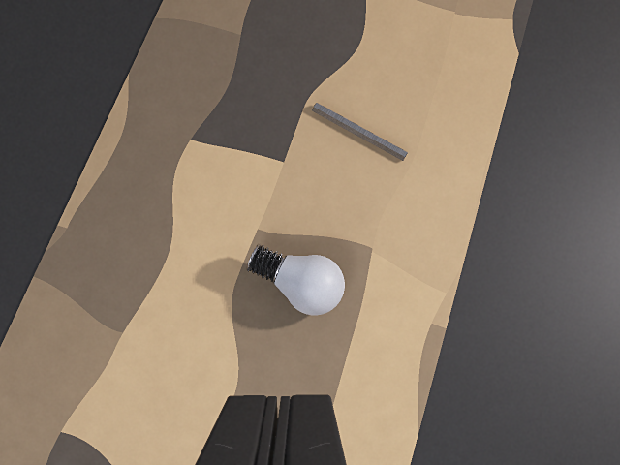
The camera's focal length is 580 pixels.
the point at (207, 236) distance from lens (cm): 33.2
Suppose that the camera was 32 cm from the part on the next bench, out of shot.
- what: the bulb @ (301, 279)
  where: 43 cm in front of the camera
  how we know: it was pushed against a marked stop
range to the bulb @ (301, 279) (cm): 43
